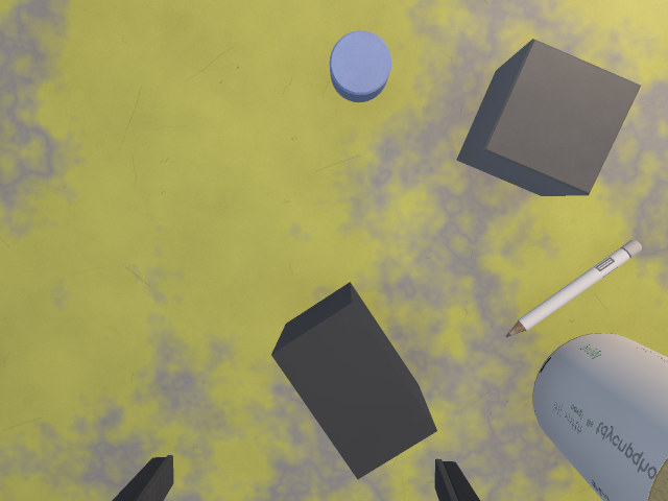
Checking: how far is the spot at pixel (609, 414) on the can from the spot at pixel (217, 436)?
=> About 20.8 cm.
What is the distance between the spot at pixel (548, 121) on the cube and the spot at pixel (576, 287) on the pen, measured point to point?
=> About 10.1 cm.
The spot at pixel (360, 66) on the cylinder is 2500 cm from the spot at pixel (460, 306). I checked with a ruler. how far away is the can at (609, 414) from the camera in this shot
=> About 20.1 cm.
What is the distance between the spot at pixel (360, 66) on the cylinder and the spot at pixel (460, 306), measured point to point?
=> That 2500 cm doesn't fit this picture. I'd estimate 14.2 cm.
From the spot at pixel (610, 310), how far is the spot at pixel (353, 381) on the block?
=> About 15.9 cm.
